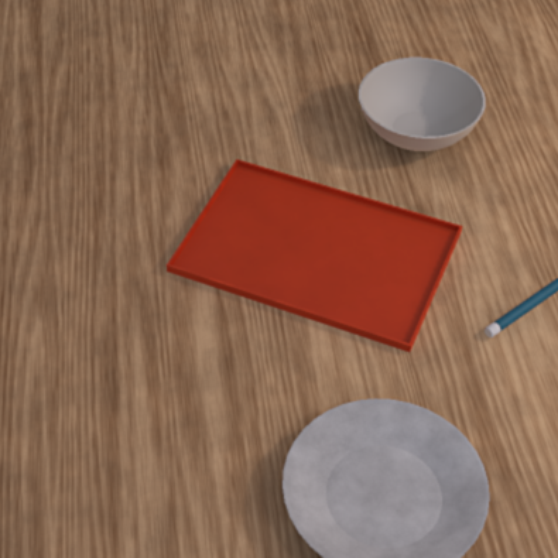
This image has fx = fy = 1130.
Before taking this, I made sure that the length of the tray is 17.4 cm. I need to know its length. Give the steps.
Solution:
Actual size ~ 17.4 cm (from the question)
No estimate is needed, so the answer is 17.4 cm.
